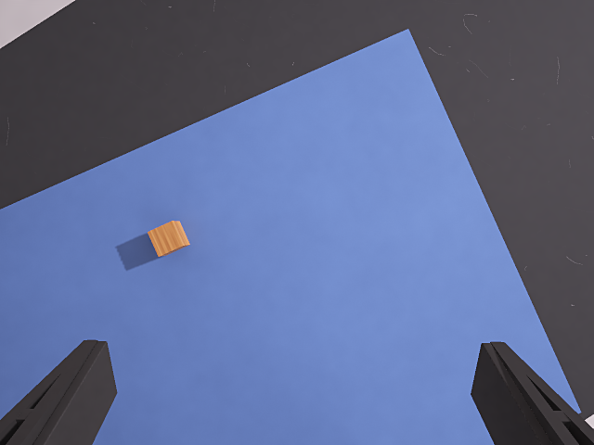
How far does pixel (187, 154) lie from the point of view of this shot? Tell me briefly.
385 mm.
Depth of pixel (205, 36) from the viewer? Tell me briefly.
Estimated at 388 mm.
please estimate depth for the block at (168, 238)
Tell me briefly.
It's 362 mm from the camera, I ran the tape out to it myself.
The answer is 362 mm.
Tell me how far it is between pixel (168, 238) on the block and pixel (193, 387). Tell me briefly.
130 mm
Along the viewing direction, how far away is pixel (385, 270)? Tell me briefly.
That's 382 mm.
